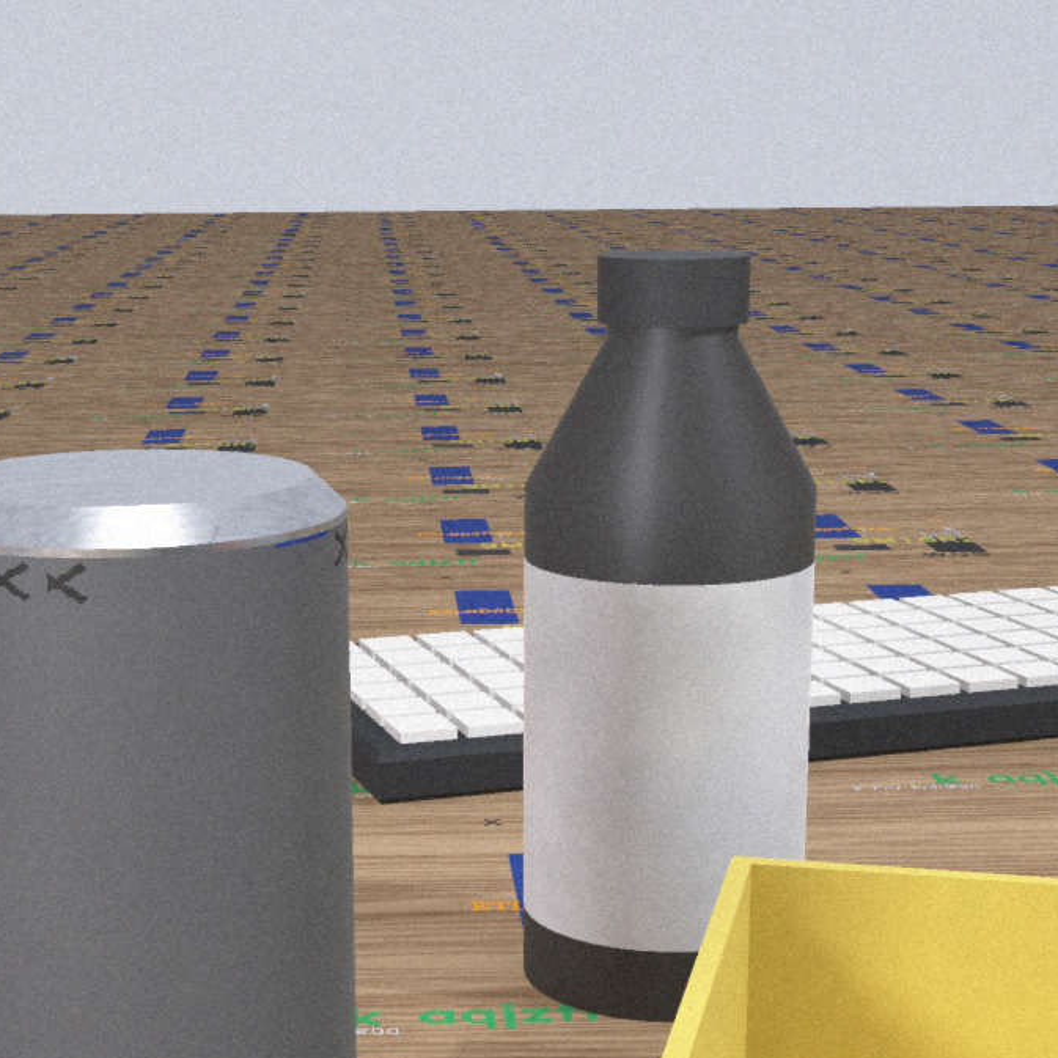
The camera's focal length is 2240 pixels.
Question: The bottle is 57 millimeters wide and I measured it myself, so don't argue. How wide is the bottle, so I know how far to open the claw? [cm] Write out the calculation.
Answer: True size = 5.7 cm (from the question)
So the width is 5.7 cm.
